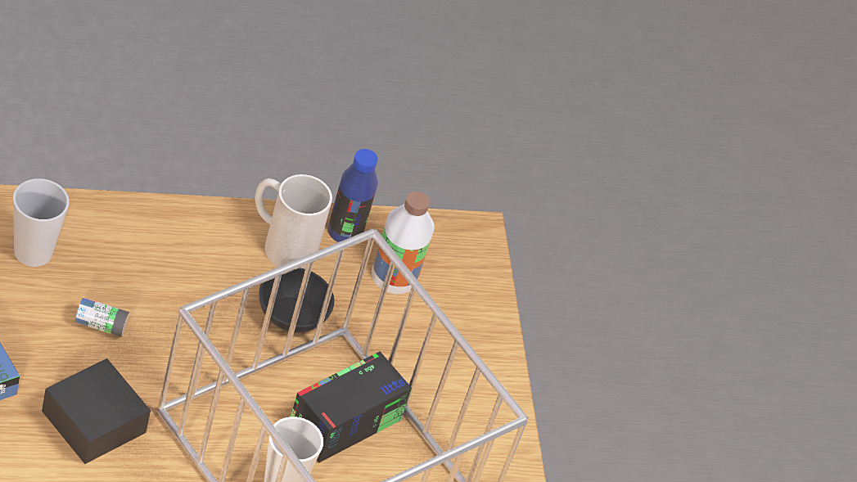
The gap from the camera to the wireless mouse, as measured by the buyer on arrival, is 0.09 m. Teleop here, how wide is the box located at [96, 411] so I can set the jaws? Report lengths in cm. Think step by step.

Distance from the camera: about 330.8 cm
Opposite edges: (57, 430), (133, 391)
Size in the image = sqrt((133 - 57)^2 + (430 - 391)^2) = 85 px
Focal length: about 2730 px
True size = distance from the camera * size in the image / focal length = 330.8 * 85 / 2730 = 10.3 cm
